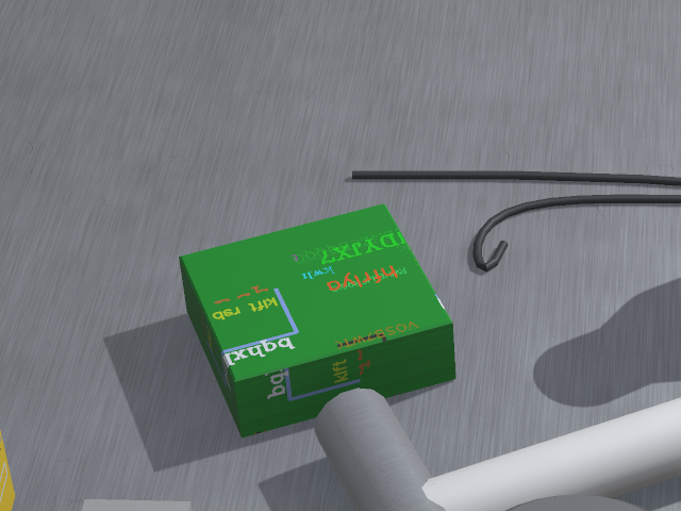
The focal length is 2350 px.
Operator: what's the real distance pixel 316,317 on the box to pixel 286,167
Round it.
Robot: As the crow flies, pixel 316,317 on the box to pixel 286,167 is 5 inches.
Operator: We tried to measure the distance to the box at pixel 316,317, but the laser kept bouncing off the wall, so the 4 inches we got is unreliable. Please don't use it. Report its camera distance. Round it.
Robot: The depth of the box at pixel 316,317 is 32 inches.
